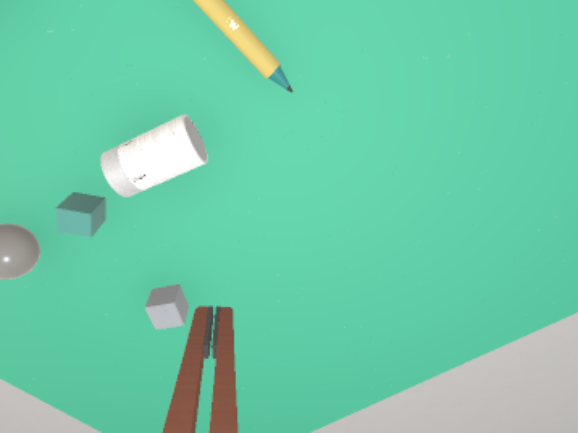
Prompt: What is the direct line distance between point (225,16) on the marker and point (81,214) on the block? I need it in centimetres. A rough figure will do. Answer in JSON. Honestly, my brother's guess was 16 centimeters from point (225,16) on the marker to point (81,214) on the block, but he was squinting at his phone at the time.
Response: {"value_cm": 15}

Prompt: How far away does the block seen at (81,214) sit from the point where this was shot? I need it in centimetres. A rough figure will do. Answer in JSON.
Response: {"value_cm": 21}

